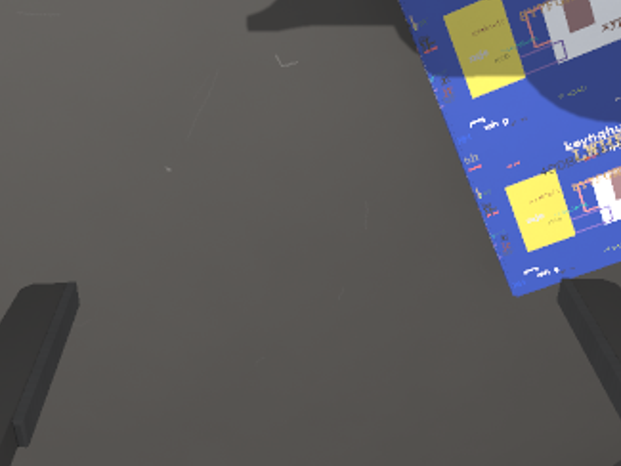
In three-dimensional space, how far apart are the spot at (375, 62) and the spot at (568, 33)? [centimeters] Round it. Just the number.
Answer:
5
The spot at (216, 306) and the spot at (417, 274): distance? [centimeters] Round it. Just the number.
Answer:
7
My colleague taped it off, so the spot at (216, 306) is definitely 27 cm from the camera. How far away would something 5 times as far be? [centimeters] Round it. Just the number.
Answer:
135
